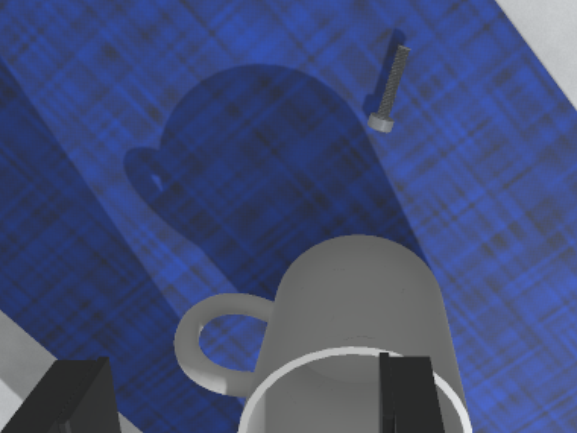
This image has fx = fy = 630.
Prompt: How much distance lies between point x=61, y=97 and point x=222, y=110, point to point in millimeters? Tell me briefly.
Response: 75 millimetres or so.

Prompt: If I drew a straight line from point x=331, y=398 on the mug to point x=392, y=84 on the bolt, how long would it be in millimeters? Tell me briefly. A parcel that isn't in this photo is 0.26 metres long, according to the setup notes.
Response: About 163 millimetres apart.

